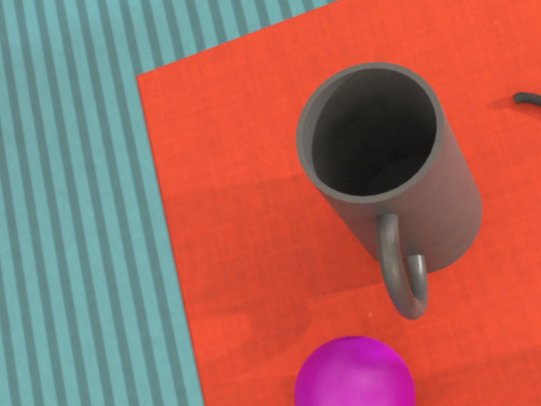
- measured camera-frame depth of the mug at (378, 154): 601 millimetres
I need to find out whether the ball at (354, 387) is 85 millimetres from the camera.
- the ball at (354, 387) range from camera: 531 millimetres
